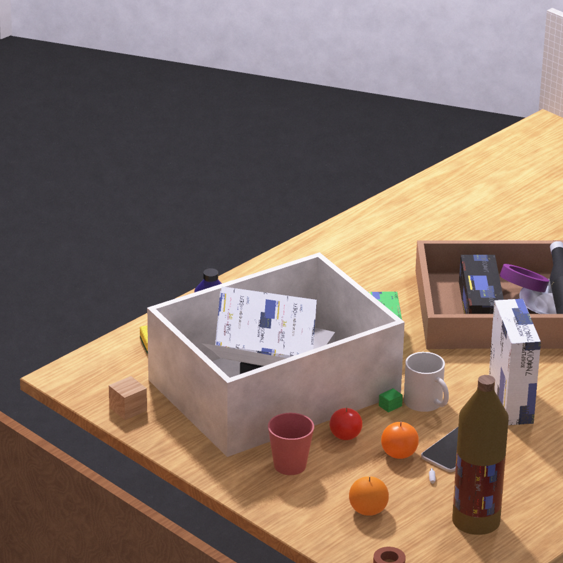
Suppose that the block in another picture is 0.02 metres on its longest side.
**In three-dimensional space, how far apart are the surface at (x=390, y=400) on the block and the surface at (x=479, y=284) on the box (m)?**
around 0.41 metres

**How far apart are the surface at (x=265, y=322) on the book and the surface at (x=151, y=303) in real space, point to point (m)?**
around 1.63 metres

